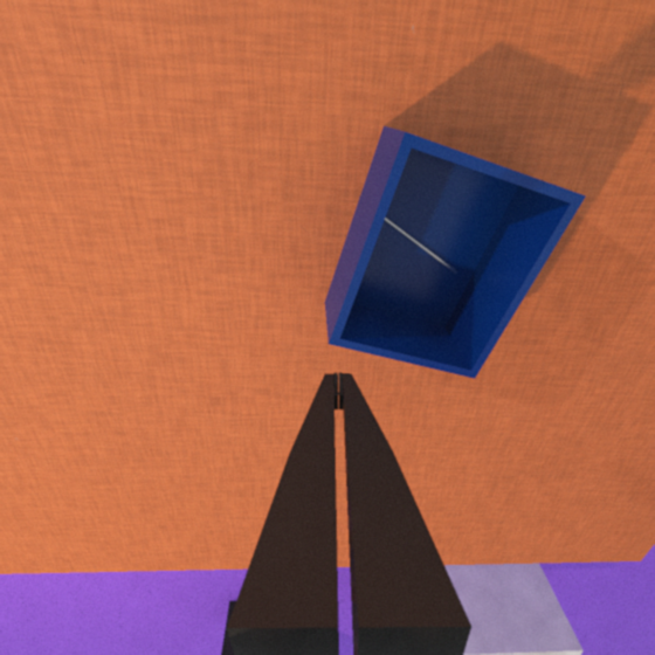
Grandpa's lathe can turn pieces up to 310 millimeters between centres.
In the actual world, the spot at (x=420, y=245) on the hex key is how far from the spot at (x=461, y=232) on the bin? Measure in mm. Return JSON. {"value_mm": 33}
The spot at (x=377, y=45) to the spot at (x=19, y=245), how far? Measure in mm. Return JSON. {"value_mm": 291}
